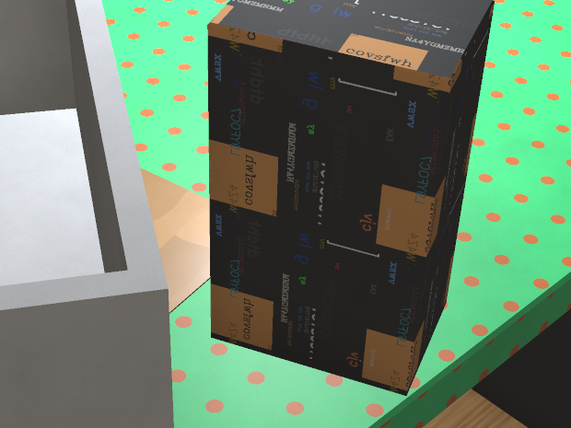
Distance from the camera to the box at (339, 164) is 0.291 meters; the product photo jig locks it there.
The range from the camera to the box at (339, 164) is 0.291 meters.
